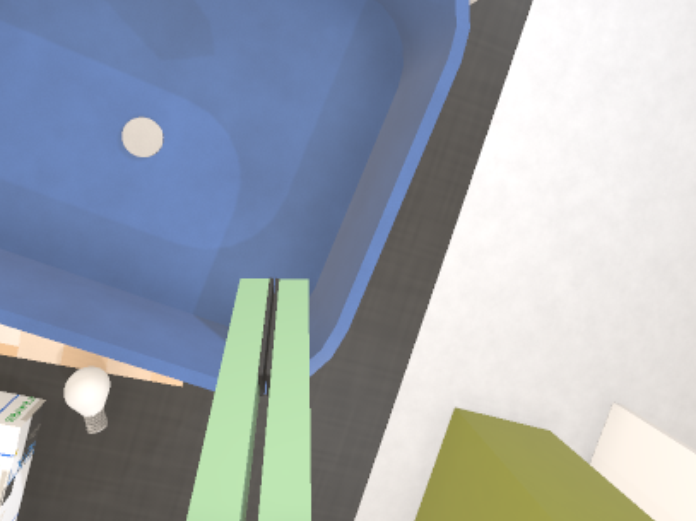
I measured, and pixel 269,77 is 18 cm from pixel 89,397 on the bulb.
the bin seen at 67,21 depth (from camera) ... 15 cm.
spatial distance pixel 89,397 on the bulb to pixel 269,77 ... 18 cm.
